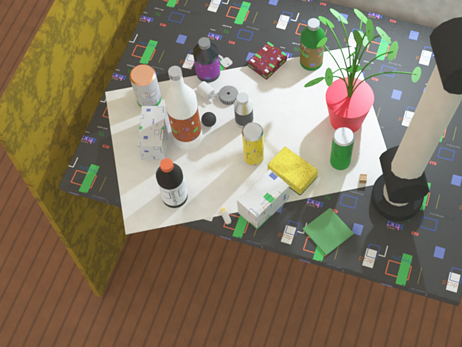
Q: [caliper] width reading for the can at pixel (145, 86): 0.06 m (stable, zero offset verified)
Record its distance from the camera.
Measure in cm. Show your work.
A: Physical span ≈ 6.0 cm (from the question)
Edge pixels: (133, 89), (157, 83)
Apparent span = sqrt((157 - 133)^2 + (89 - 83)^2) = 25 px
Focal length ≈ 810 px
Depth = focal length * physical span / apparent span = 810 * 6.0 / 25 = 194.4 cm
